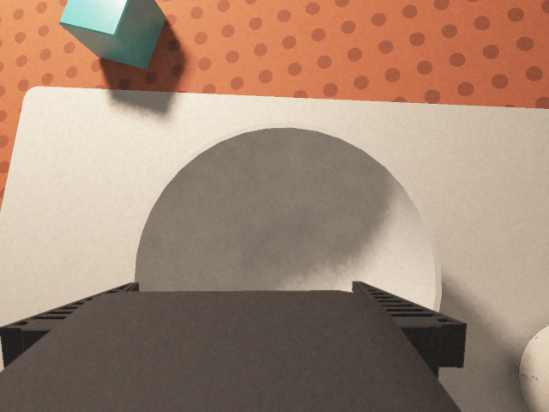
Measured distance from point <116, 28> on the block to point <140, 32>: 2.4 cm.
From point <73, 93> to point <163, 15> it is 9.1 cm.
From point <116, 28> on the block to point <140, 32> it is 2.4 cm.
